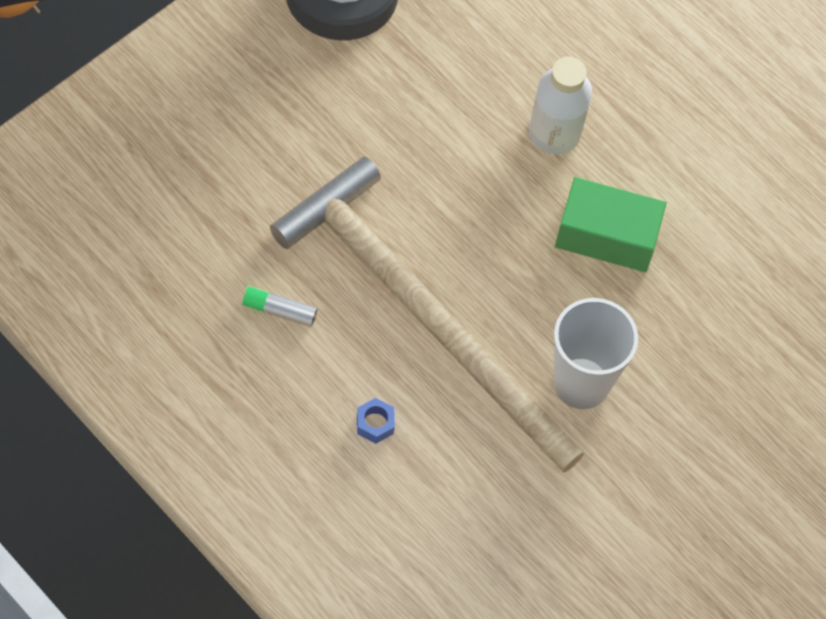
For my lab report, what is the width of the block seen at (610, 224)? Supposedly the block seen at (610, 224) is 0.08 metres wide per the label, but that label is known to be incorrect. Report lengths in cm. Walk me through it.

Depth: about 238.8 cm
Endpoints: (564, 212), (657, 237)
Apparent size = sqrt((657 - 564)^2 + (237 - 212)^2) = 96 px
Focal length: about 2680 px
True size = depth * apparent size / focal length = 238.8 * 96 / 2680 = 8.6 cm
